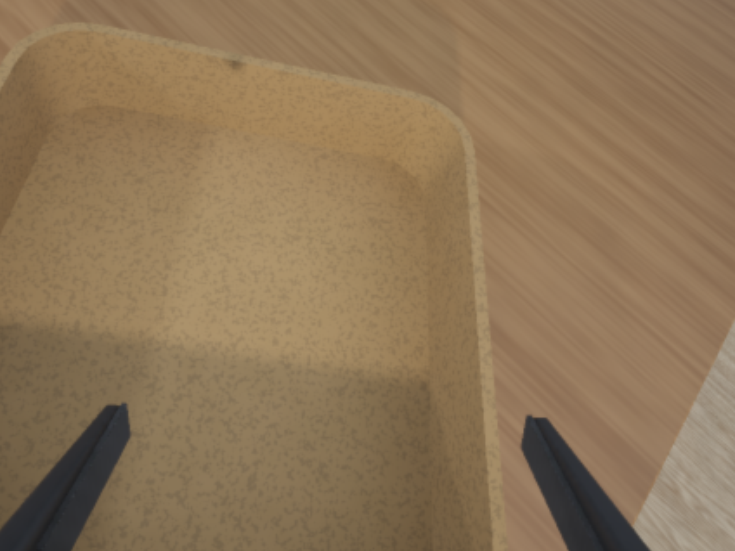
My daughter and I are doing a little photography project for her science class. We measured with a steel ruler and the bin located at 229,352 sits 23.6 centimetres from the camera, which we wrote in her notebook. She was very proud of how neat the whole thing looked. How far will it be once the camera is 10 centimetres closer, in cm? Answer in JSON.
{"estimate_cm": 13.6}
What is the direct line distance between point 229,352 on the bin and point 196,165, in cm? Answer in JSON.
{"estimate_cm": 10.6}
